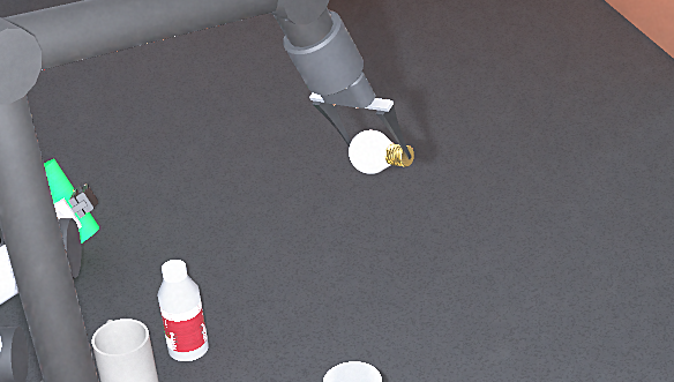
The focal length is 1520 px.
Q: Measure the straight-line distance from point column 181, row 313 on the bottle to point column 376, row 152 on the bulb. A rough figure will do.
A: 0.3 meters
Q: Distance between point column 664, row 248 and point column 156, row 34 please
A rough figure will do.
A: 0.9 meters
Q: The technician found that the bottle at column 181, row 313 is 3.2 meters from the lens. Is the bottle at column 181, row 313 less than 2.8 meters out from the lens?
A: No
